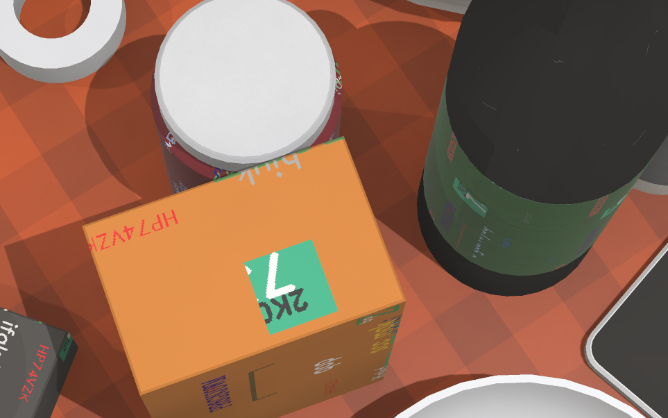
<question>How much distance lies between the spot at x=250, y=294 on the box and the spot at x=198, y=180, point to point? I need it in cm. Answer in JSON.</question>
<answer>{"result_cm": 8.4}</answer>
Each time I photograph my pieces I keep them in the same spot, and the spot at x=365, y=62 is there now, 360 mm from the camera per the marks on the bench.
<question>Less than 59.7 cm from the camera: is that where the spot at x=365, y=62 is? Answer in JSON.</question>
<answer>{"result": true}</answer>
